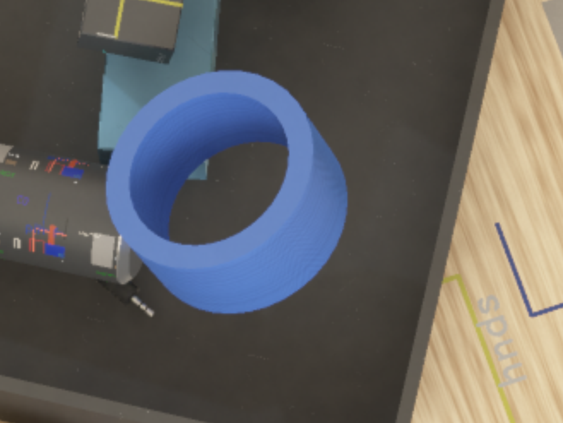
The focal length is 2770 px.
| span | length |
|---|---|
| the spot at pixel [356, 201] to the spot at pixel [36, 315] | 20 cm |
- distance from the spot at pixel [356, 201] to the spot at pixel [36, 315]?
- 20 cm.
